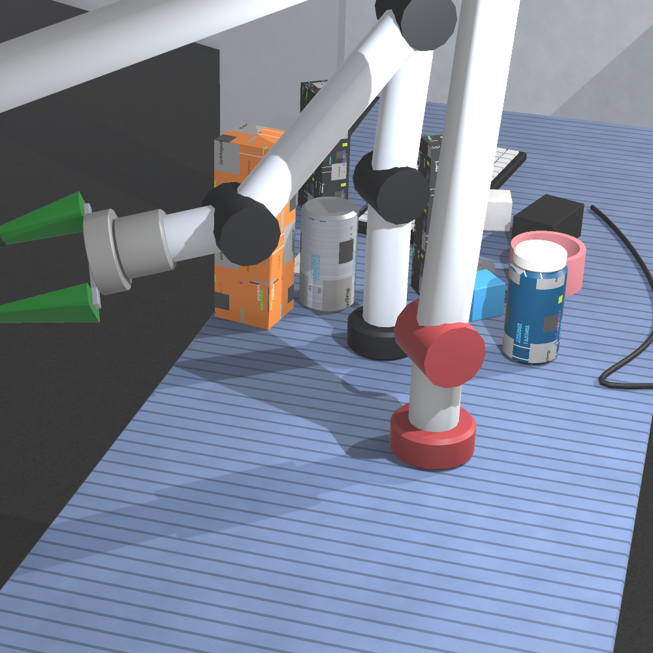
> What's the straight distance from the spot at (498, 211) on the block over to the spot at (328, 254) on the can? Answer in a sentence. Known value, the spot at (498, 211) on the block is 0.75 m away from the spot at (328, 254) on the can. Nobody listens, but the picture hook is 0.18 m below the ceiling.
From the spot at (498, 211) on the block to the spot at (328, 254) on the can it is 0.75 m.
